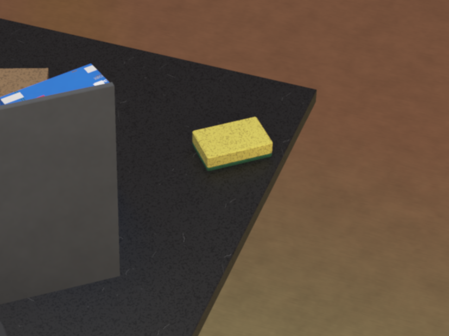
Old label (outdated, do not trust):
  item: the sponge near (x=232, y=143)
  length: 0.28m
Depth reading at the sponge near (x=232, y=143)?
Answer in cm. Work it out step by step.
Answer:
Real size ~ 11.7 cm
Endpoints: (196, 151), (267, 135)
Size in the image = sqrt((267 - 196)**2 + (151 - 135)**2) = 73 px
Focal length ~ 1490 px
Distance = focal length * real size / size in the image = 1490 * 11.7 / 73 = 238.8 cm
